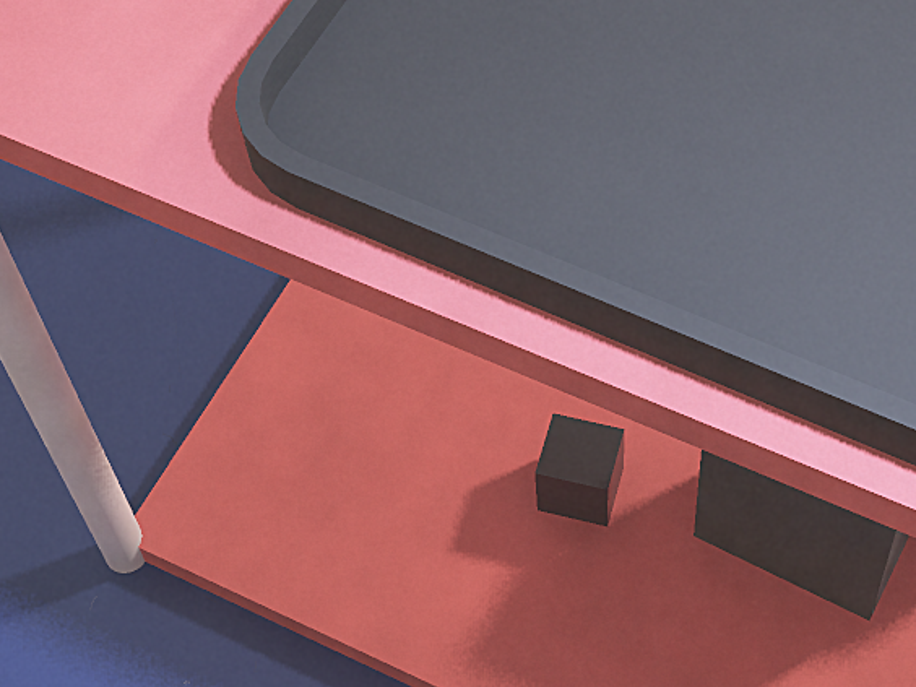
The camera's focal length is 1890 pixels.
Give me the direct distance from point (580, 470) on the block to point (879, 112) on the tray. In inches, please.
Roughly 10.8 in.
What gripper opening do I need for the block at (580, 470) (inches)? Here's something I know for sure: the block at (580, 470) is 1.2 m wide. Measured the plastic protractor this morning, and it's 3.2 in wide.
It looks closer to 1.2 in, so I'd double-check that 1.2 m.
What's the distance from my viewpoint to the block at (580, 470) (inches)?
I'd estimate 29 in.
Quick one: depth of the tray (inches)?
It's about 20 in away.
